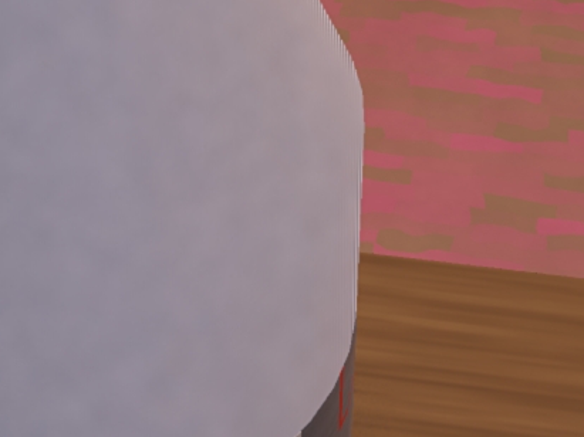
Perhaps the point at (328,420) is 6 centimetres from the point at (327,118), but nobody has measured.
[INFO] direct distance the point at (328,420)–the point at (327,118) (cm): 5
